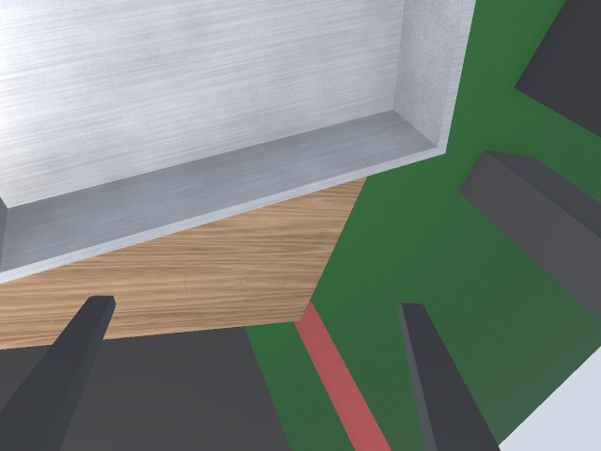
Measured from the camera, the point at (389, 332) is 230 cm away.
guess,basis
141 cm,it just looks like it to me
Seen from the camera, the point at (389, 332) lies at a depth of 230 cm.
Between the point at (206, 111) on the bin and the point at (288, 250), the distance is 14 cm.
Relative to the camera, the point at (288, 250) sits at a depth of 36 cm.
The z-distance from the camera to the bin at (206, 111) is 26 cm.
